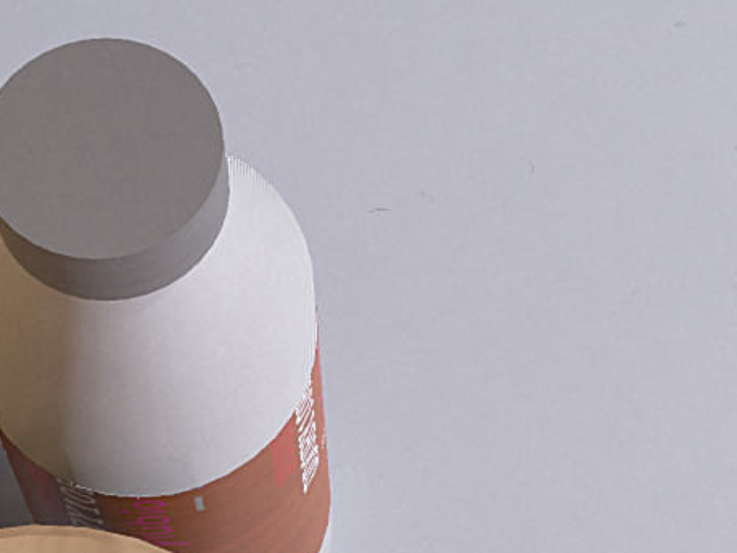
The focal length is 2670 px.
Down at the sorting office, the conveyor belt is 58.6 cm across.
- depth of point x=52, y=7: 50.5 cm
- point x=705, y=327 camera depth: 47.8 cm
